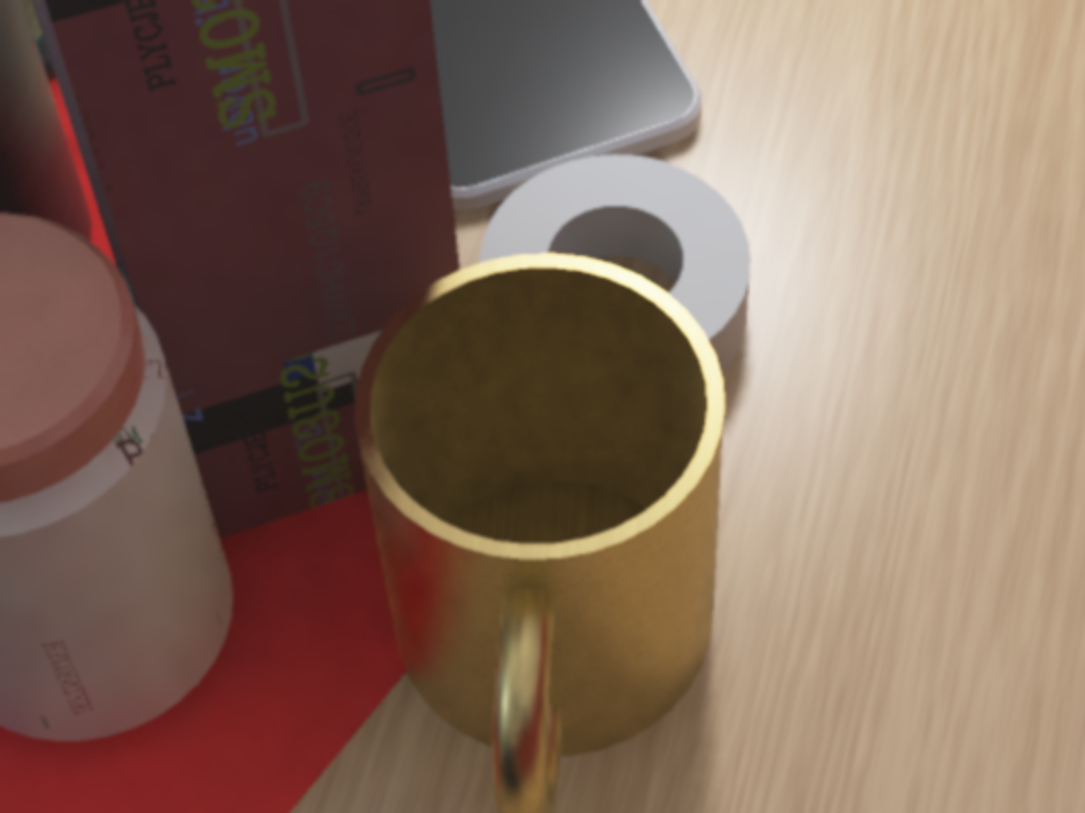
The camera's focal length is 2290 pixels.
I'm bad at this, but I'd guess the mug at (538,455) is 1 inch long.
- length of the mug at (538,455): 4.2 inches
